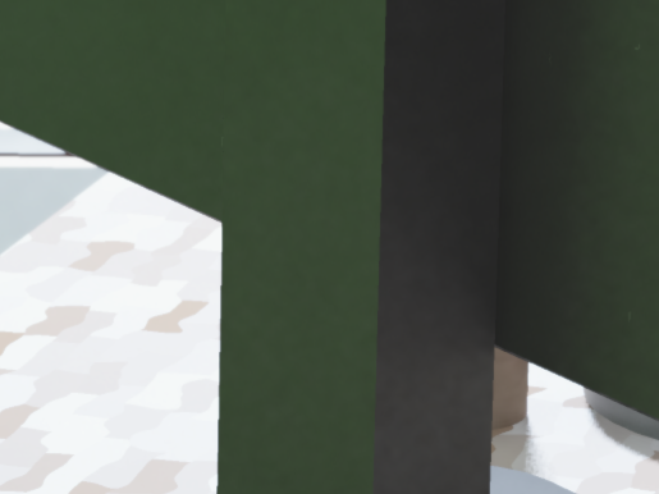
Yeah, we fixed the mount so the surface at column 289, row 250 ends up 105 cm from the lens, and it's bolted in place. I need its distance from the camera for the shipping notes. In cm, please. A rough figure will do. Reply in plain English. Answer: From what you told me, 105 cm.
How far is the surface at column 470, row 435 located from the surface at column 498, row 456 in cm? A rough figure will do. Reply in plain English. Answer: I get 20 cm.
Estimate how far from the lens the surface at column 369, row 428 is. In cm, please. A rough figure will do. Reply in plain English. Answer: It's 103 cm away.
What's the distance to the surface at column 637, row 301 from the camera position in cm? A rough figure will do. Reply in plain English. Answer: 100 cm.
